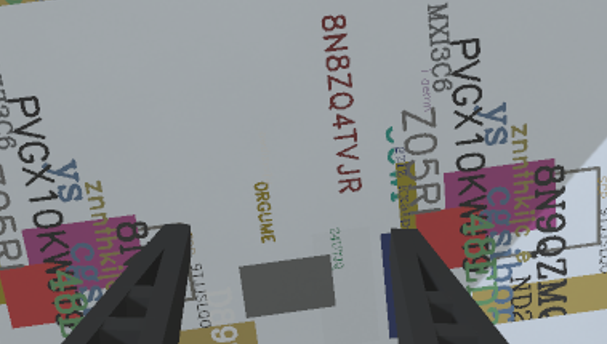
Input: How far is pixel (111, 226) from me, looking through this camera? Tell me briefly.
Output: Approximately 24.9 cm.
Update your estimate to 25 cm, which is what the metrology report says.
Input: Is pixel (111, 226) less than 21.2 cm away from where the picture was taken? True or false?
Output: false
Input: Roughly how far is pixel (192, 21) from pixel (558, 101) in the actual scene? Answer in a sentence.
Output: I get 7.5 cm.
